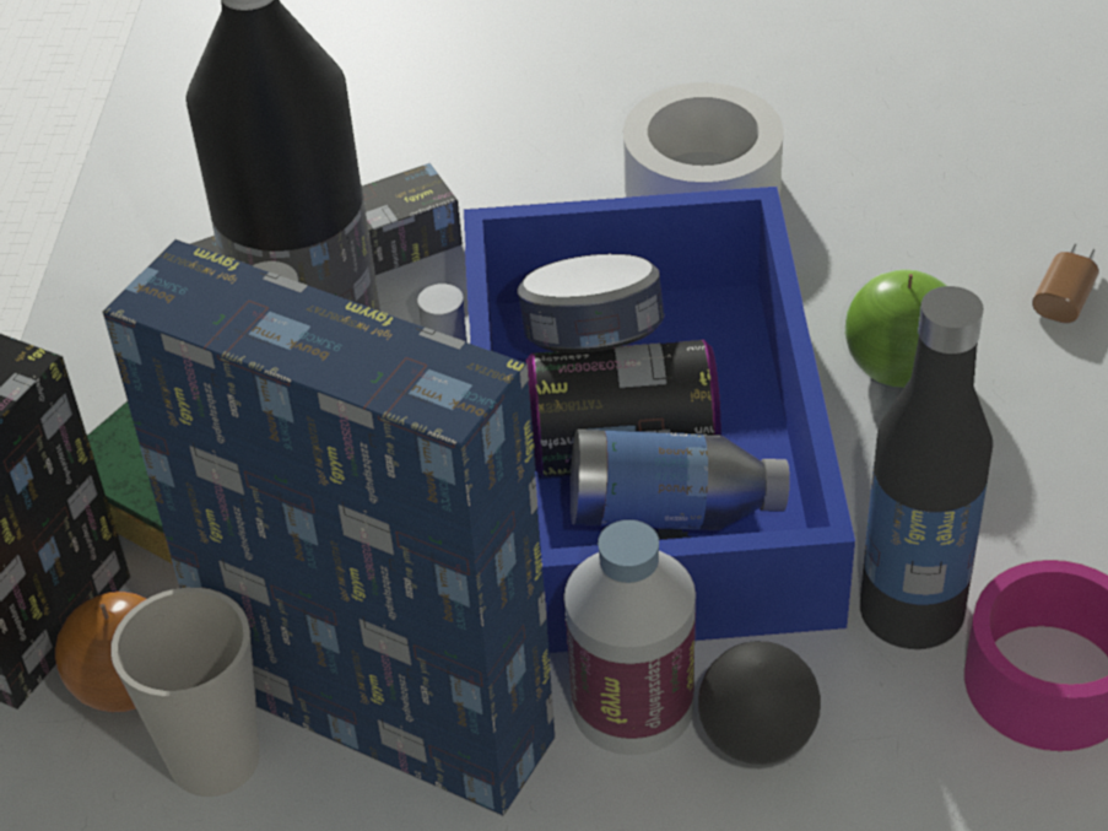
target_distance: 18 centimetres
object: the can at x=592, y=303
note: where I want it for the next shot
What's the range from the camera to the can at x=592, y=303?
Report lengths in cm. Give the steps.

Real span ~ 8.2 cm
Edge pixels: (522, 313), (661, 293)
Apparent span = sqrt((661 - 522)**2 + (313 - 293)**2) = 140 px
Focal length ~ 2030 px
Depth = focal length * real span / apparent span = 2030 * 8.2 / 140 = 118.9 cm
